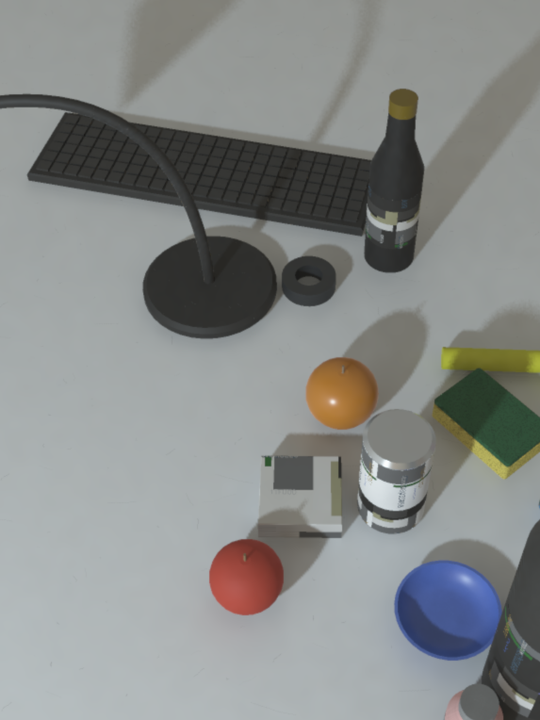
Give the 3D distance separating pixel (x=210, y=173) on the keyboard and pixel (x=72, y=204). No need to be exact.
approx. 18 centimetres
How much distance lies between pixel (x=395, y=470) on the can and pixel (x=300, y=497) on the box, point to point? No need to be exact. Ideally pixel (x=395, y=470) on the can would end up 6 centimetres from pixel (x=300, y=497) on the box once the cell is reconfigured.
approx. 13 centimetres
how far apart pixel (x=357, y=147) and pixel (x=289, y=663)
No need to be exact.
approx. 71 centimetres
